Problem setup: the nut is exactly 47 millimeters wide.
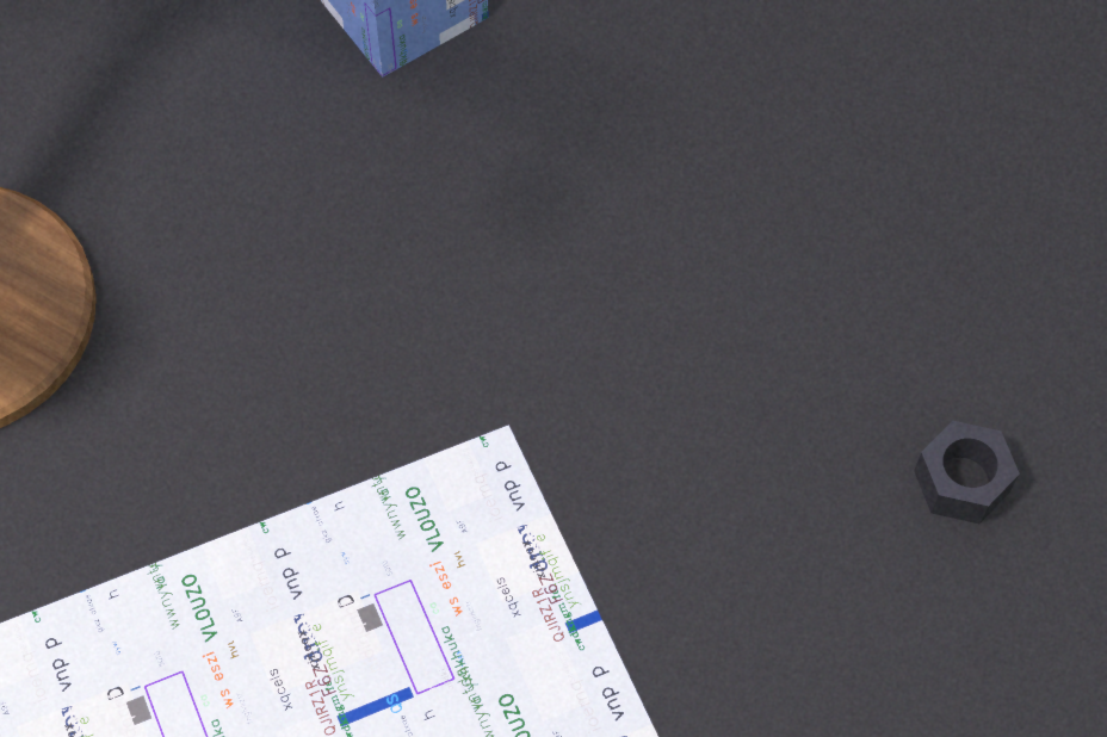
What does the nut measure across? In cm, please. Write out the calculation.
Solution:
Physical size ≈ 4.7 cm (given)
Answer: 4.7 cm
